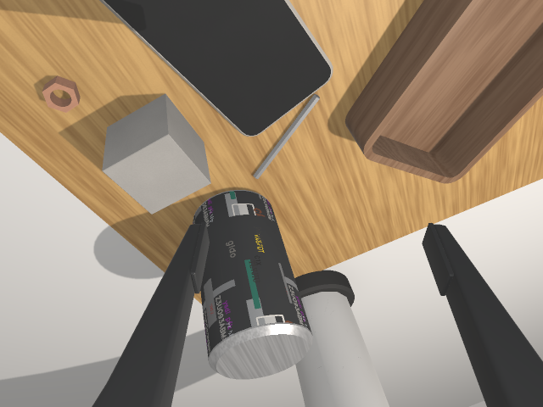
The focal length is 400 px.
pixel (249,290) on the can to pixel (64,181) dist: 0.146 m.
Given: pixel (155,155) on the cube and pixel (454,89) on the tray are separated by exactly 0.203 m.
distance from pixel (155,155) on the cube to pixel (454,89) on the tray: 0.203 m.
